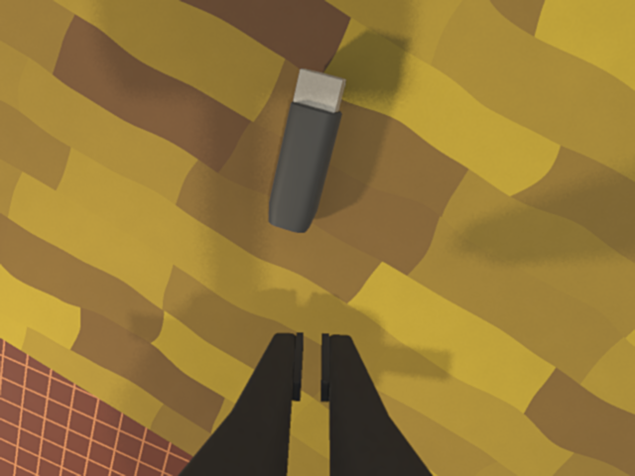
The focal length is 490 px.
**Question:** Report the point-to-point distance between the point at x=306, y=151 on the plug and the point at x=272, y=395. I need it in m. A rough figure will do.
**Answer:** About 0.07 metres.

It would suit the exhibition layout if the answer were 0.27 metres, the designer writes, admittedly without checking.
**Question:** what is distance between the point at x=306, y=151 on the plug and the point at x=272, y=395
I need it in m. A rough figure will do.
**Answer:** About 0.07 metres.

